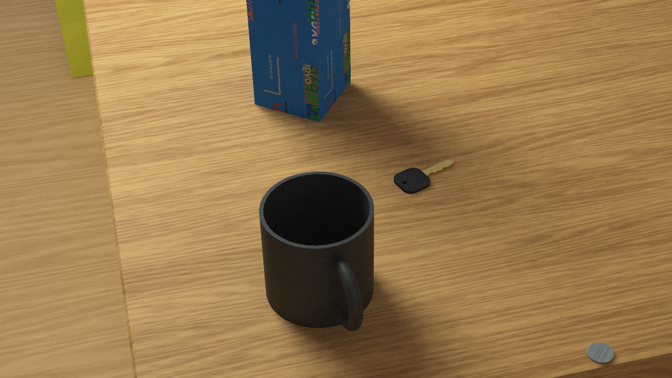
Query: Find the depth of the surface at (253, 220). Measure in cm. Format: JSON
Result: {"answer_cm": 88.9}
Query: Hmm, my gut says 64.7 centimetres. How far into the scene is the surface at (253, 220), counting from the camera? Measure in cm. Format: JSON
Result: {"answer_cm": 88.9}
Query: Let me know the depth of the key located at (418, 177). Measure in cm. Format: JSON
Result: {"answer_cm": 92.1}
